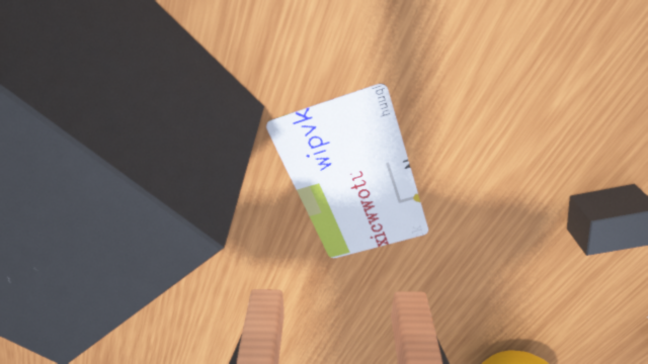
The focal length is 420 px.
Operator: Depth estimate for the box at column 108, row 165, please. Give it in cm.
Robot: Approx. 9.2cm.
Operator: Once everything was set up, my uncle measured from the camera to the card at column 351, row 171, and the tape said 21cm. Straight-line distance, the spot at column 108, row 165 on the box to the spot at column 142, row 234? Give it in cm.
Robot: Approx. 2.1cm.
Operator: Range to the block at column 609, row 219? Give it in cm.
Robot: Approx. 20cm.
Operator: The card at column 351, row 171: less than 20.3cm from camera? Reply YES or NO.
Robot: NO.
